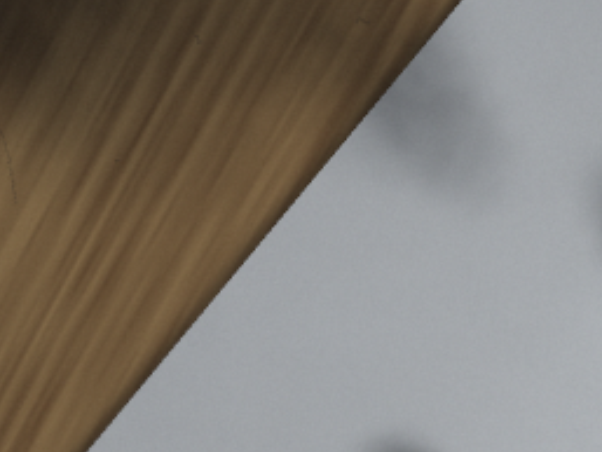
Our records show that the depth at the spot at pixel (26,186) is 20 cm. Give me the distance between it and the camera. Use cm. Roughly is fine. 20 cm
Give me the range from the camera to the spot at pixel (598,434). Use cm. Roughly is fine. 17 cm
